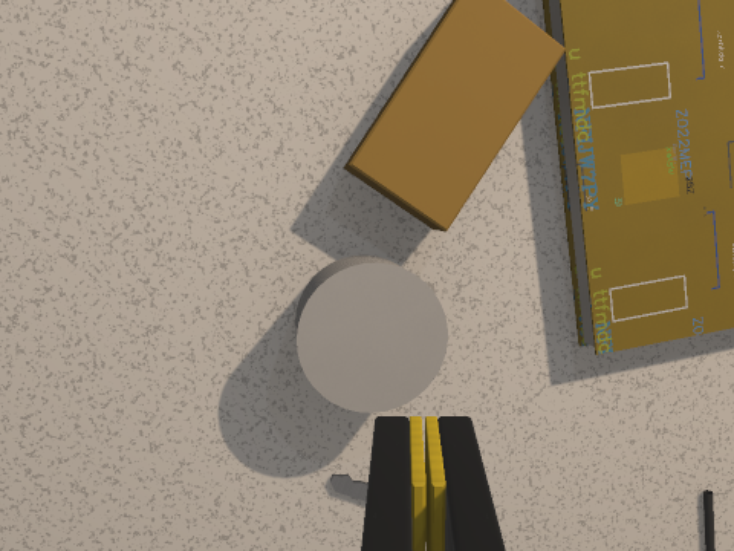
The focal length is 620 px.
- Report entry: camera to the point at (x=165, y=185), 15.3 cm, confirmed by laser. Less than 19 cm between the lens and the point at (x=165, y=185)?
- yes
